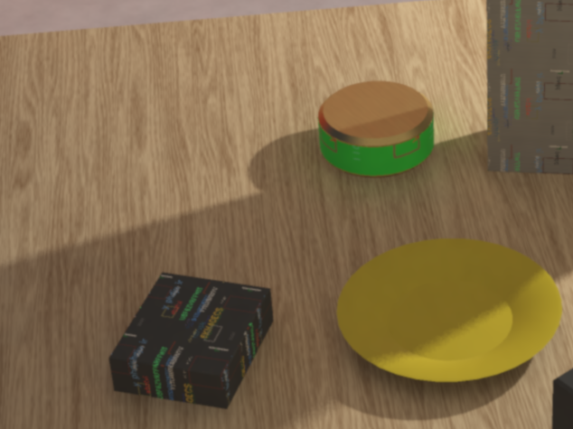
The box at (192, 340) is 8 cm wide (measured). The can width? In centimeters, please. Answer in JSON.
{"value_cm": 8}
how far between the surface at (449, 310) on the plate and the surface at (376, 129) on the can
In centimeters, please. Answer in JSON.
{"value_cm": 17}
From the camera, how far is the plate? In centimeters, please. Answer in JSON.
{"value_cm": 118}
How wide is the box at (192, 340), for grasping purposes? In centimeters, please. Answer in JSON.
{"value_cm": 8}
